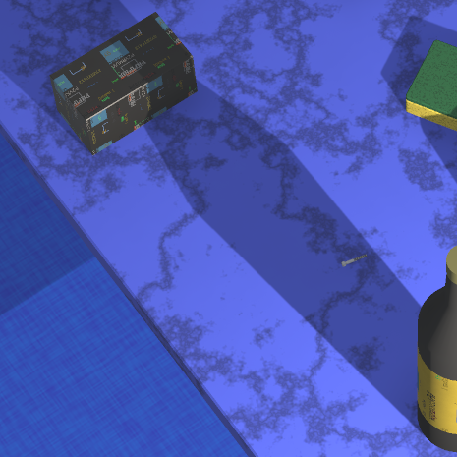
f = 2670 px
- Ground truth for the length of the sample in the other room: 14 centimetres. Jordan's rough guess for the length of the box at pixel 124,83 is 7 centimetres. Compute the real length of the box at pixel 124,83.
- ~14 centimetres
